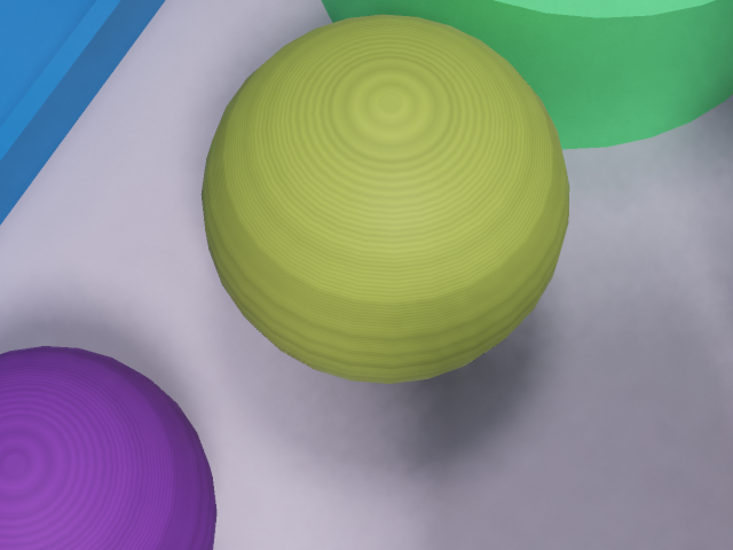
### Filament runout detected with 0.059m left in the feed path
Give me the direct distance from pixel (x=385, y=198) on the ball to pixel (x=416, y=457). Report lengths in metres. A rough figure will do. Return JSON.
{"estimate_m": 0.07}

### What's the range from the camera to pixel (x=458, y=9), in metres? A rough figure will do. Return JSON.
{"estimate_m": 0.27}

